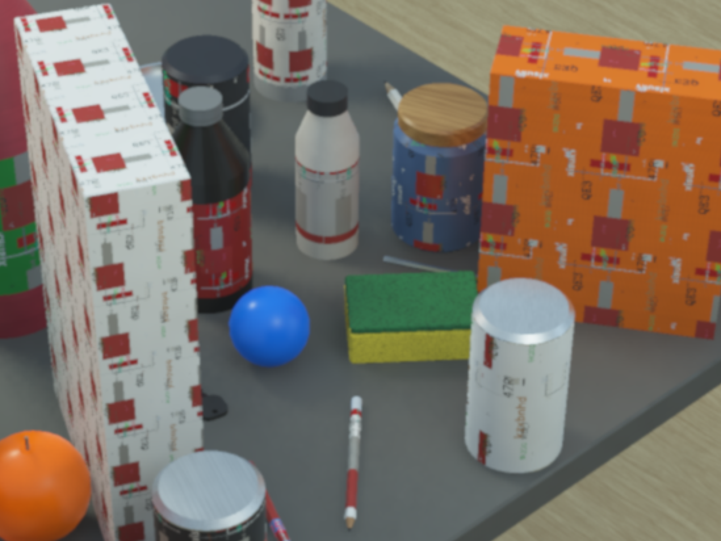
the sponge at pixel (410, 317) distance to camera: 147.2 centimetres
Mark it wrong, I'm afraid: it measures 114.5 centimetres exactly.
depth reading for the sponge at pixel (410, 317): 114.5 centimetres
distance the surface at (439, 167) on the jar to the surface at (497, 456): 19.4 centimetres
